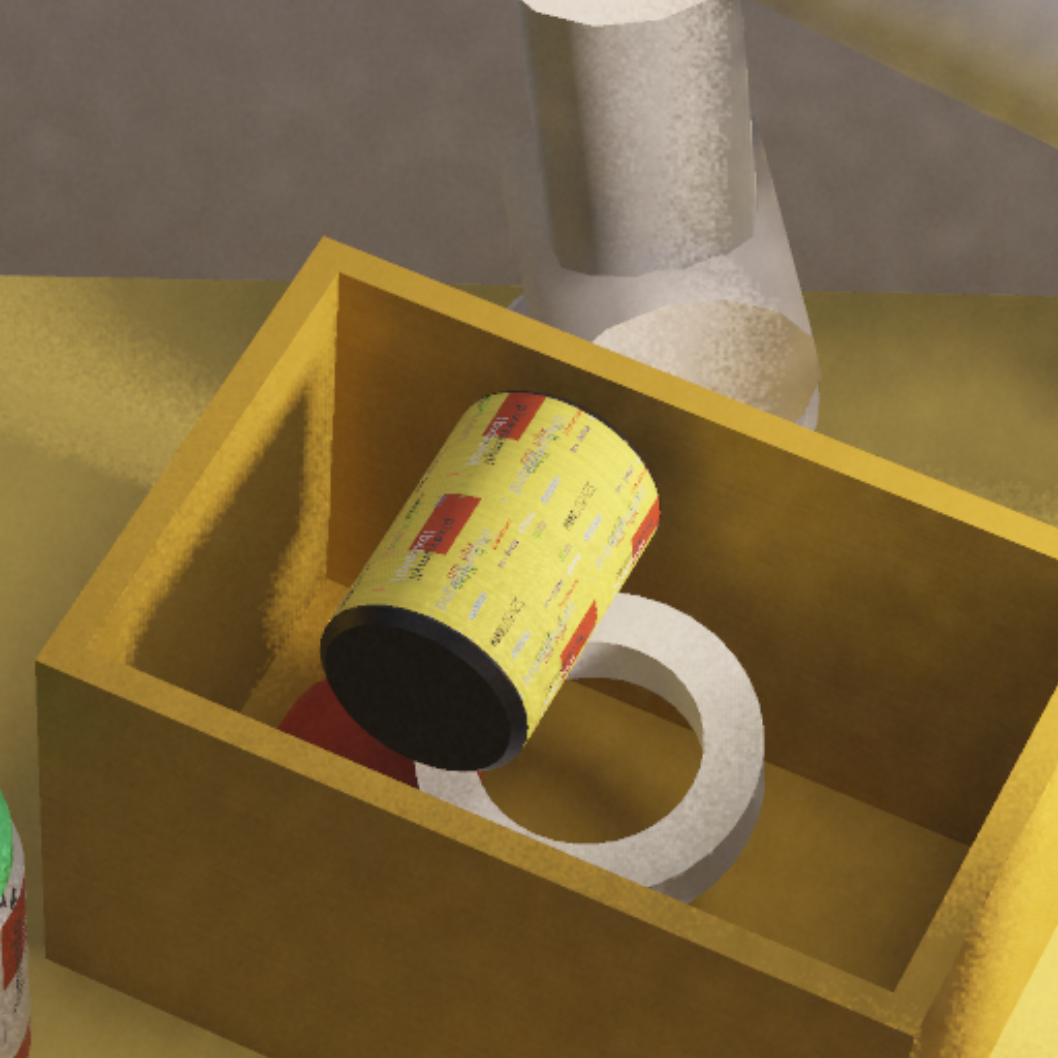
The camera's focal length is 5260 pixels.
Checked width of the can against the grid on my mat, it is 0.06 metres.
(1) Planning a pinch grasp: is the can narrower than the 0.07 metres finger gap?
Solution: Yes
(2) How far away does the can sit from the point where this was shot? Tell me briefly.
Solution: That's 1.38 metres.
